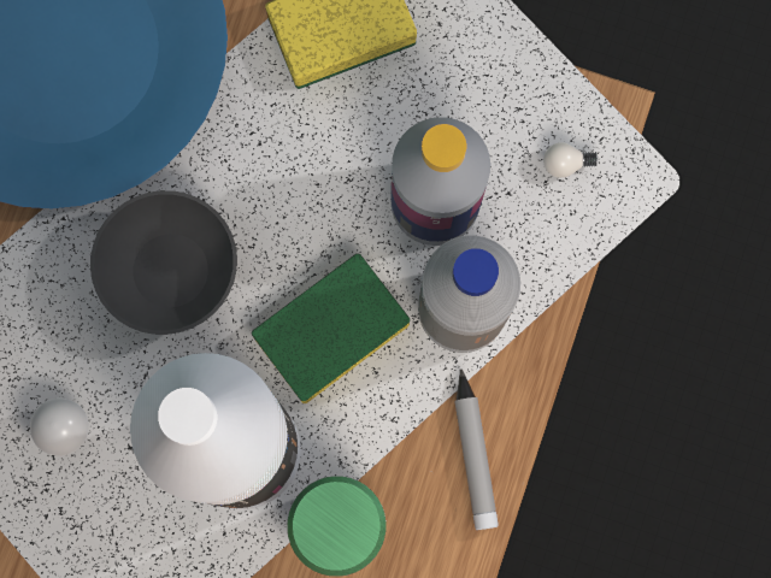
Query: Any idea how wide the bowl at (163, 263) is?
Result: The span of the bowl at (163, 263) from edge to edge is 10.9 centimetres.
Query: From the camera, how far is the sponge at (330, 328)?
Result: The range from the camera to the sponge at (330, 328) is 104.9 centimetres.
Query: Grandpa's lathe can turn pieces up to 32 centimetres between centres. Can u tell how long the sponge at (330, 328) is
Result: Along its longest axis, the sponge at (330, 328) measures 10 centimetres.
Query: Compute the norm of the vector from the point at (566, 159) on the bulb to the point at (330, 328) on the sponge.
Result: In the real scene, the point at (566, 159) on the bulb and the point at (330, 328) on the sponge are separated by 22.2 centimetres, point to point.
